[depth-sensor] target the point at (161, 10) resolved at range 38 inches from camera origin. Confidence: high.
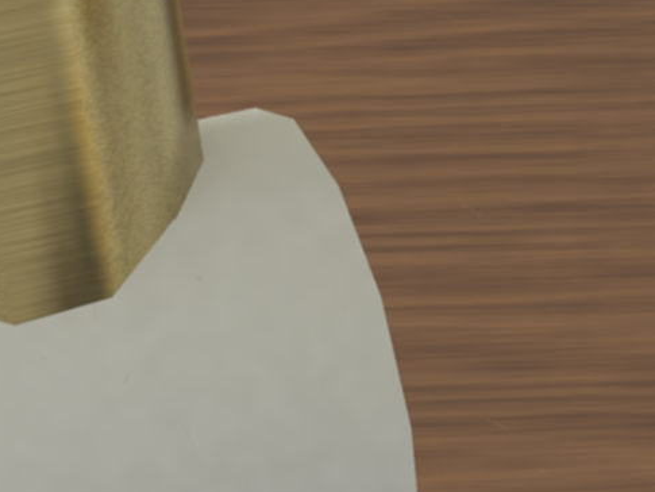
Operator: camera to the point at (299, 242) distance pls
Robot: Approximately 38 inches.
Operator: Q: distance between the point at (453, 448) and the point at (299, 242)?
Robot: Approximately 63.2 inches.
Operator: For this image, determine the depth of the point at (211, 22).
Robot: Approximately 113.5 inches.
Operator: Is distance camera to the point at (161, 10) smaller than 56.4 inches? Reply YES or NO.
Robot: YES.
